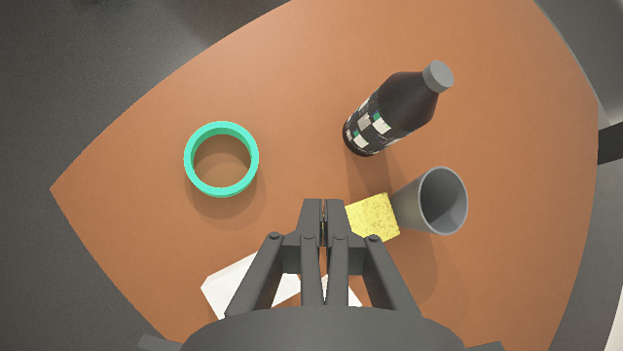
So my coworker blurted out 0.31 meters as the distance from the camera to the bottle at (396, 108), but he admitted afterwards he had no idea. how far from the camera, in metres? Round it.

0.27 meters

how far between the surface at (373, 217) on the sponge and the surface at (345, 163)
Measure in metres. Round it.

0.09 meters

